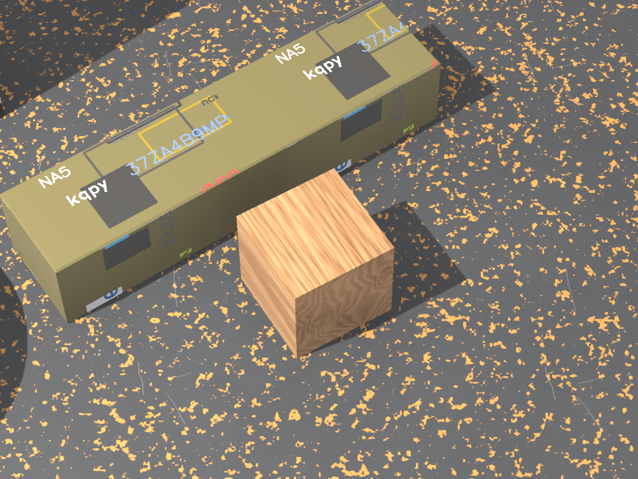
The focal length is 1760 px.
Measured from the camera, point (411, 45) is 29.7 inches away.
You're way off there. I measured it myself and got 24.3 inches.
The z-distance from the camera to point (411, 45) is 24.3 inches.
